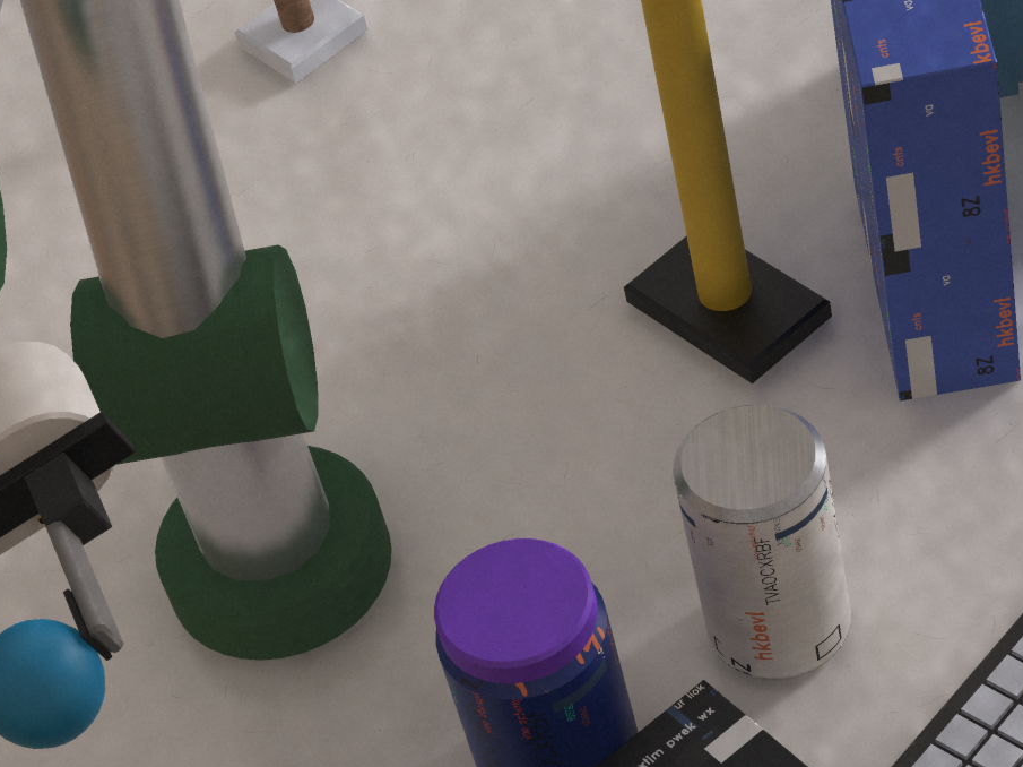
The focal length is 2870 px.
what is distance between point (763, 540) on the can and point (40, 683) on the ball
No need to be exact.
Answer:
40 cm
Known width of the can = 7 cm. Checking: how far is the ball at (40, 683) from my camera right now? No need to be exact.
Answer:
101 cm
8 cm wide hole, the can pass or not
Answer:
yep
